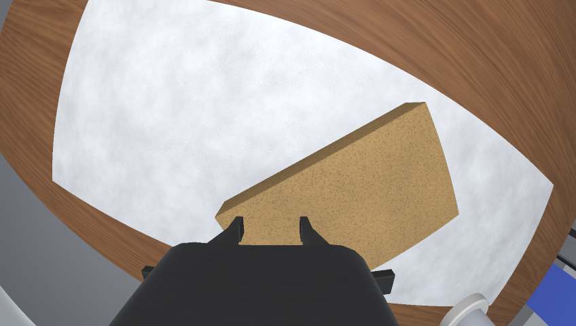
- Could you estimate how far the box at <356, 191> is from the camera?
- 16.7 centimetres
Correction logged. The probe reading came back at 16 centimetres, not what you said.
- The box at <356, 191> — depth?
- 16 centimetres
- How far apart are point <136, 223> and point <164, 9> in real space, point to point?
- 20.2 centimetres
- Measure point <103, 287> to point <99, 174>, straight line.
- 186.5 centimetres
